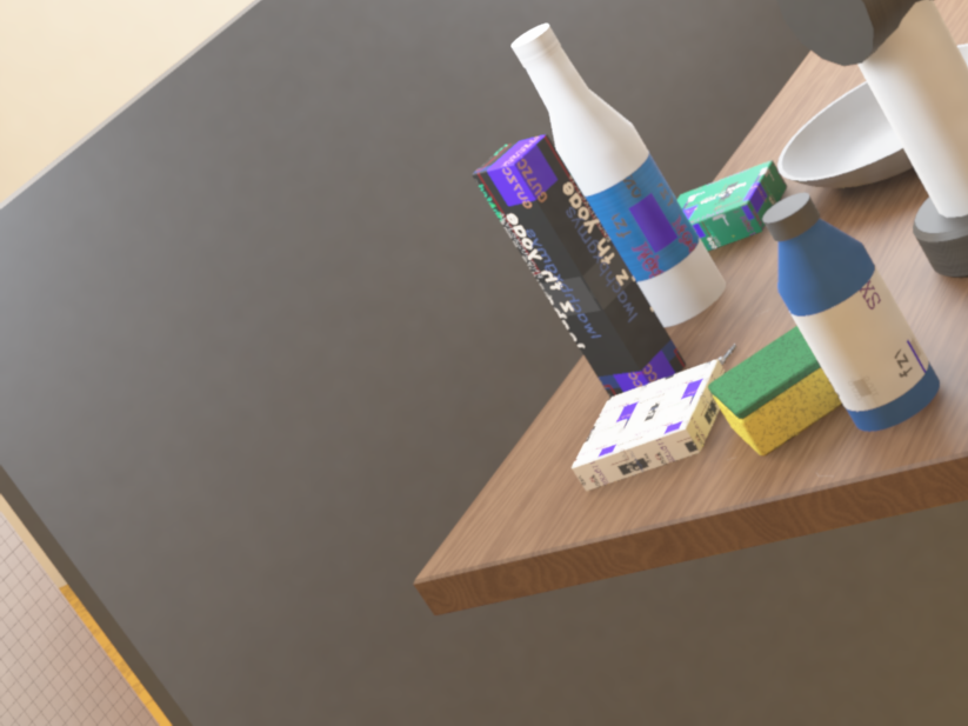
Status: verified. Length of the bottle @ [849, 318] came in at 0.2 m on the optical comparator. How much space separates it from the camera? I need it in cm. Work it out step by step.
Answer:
Real size: about 20.0 cm, as given
Edge pixels: (782, 200), (907, 420)
Size in pixels = sqrt((907 - 782)^2 + (420 - 200)^2) = 253 px
Focal length: about 2150 px
Depth = focal length * real size / size in pixels = 2150 * 20.0 / 253 = 170.0 cm
